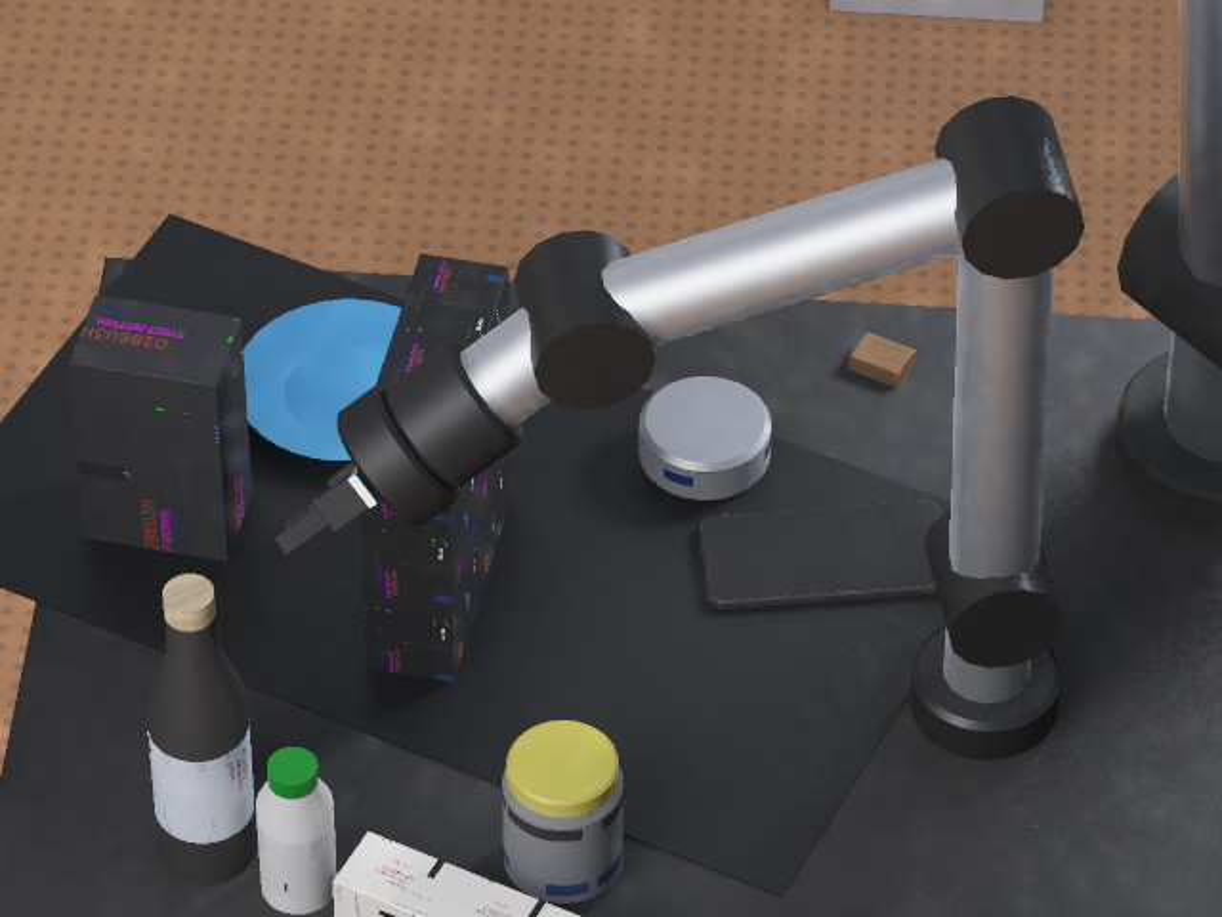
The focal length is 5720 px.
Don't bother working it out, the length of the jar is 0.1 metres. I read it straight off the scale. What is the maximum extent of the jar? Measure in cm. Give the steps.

Physical size ~ 10.0 cm (your figure)
Answer: 10.0 cm
